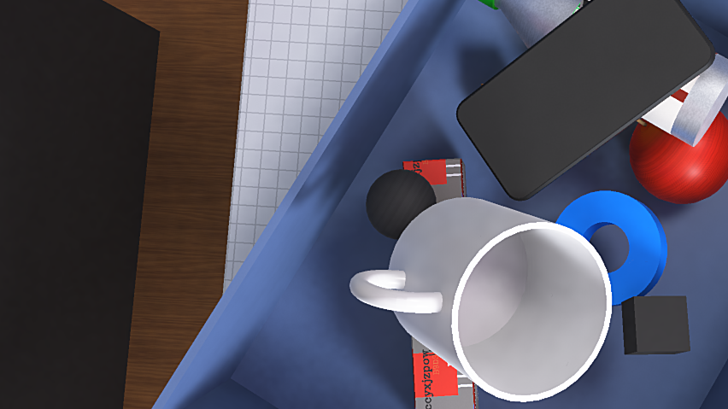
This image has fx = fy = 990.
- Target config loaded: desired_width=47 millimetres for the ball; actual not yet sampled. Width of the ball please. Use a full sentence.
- Edge to edge, the ball spans 40 millimetres.
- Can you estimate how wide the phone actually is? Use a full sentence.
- The phone has a width of 71 millimetres.
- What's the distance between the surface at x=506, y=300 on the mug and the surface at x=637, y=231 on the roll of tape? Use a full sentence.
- Taking depth into account, the surface at x=506, y=300 on the mug and the surface at x=637, y=231 on the roll of tape are 93 millimetres apart.
